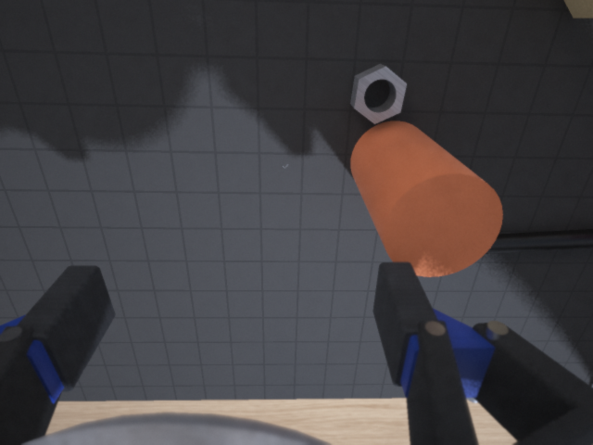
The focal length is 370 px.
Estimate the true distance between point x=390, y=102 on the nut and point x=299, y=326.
around 135 millimeters
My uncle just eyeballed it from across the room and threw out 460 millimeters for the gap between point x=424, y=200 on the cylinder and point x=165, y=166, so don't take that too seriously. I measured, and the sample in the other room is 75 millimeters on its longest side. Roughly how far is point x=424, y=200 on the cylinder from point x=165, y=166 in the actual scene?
around 116 millimeters
